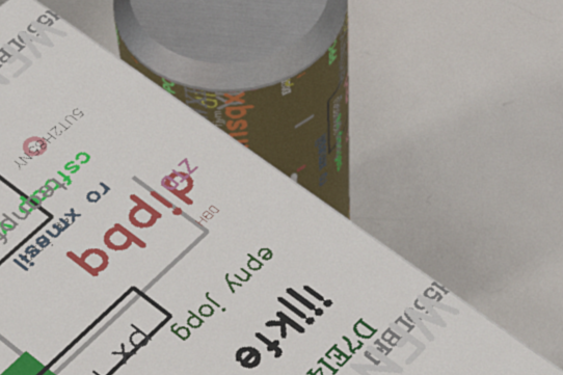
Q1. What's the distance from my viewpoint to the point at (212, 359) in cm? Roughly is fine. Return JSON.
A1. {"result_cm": 31}

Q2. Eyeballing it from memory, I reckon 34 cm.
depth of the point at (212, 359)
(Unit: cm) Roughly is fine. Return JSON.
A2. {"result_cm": 31}

